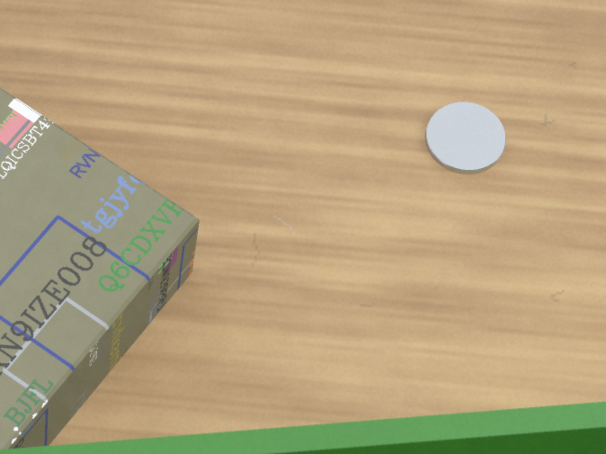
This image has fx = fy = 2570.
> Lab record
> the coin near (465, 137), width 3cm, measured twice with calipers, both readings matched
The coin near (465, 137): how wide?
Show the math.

True size = 3.0 cm (your figure)
Answer: 3.0 cm
